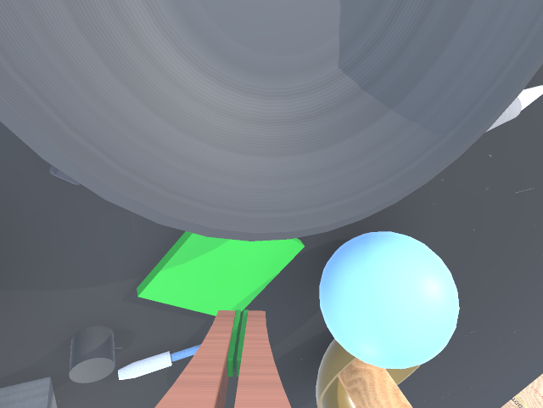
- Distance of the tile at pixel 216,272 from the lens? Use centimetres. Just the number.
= 15
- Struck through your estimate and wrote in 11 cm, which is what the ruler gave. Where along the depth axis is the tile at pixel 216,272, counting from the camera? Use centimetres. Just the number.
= 11
